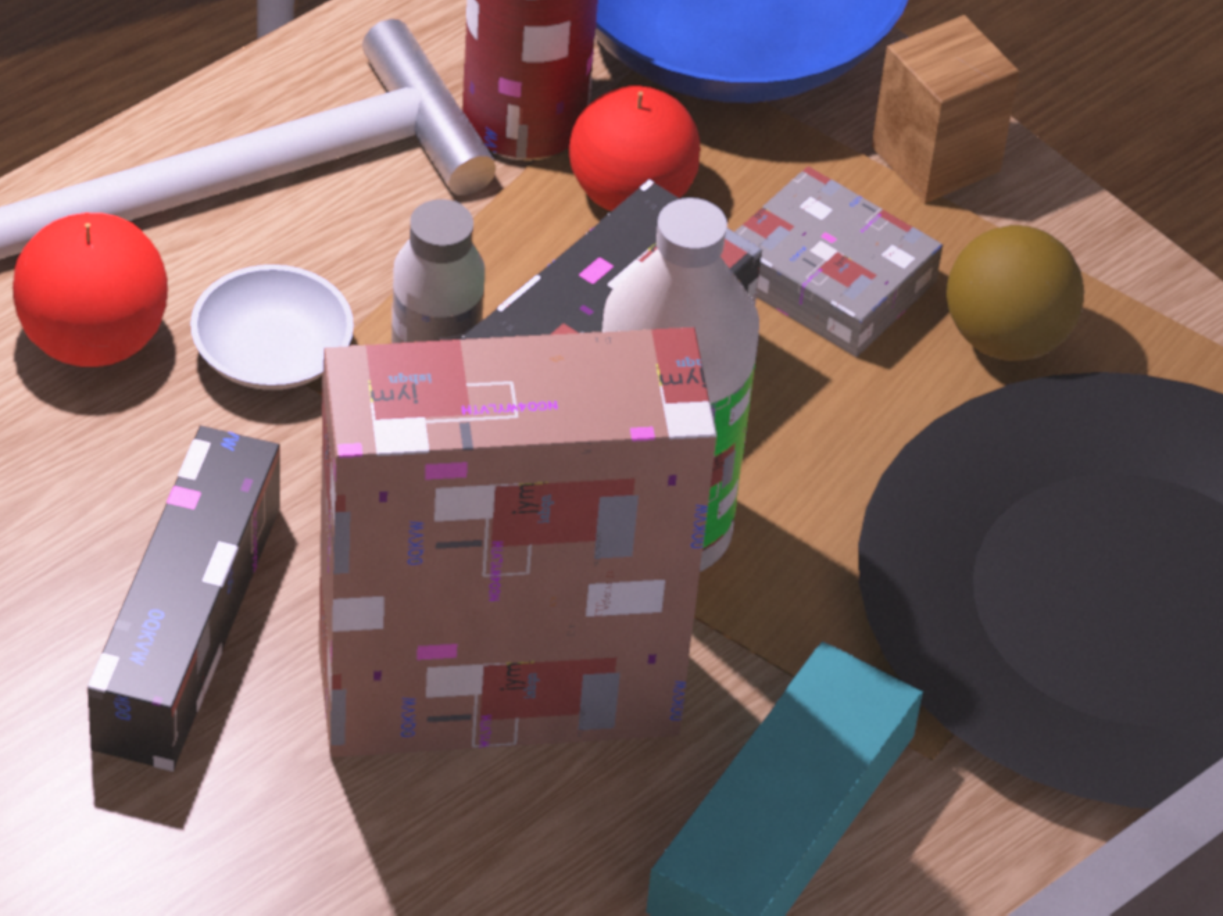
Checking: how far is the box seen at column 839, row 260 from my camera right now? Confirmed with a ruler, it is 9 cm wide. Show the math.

Real size ≈ 9.0 cm (given)
Endpoints: (754, 213), (909, 306)
Size in the image = sqrt((909 - 754)^2 + (306 - 213)^2) = 181 px
Focal length ≈ 4110 px
Depth = focal length * real size / size in the image = 4110 * 9.0 / 181 = 204.4 cm
